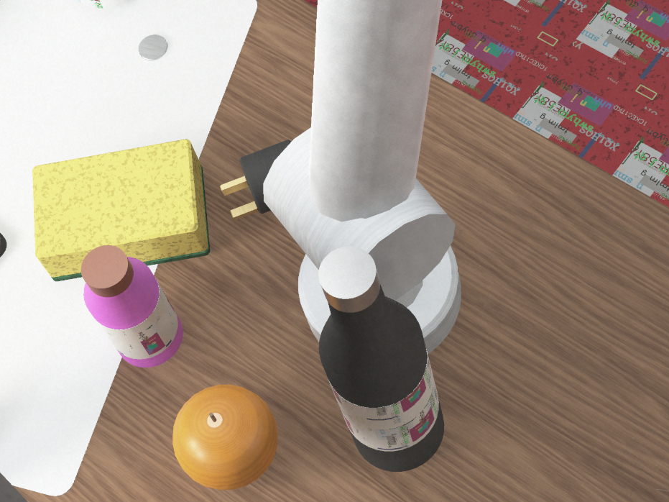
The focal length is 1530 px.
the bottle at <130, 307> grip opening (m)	0.046
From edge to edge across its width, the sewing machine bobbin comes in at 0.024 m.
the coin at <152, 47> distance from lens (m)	1.142
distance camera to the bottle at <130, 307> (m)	0.964
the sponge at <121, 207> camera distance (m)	1.044
